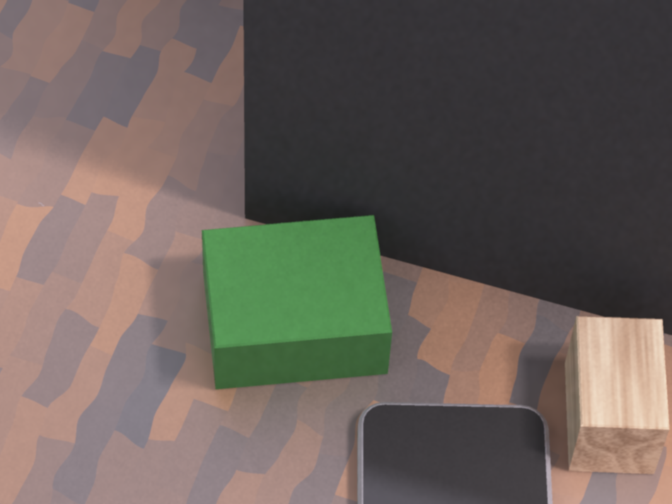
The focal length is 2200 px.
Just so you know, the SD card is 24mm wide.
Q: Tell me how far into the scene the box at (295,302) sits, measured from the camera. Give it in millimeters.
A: 870
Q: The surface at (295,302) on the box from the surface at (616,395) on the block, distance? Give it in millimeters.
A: 130
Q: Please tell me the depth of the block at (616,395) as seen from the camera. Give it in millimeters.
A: 844
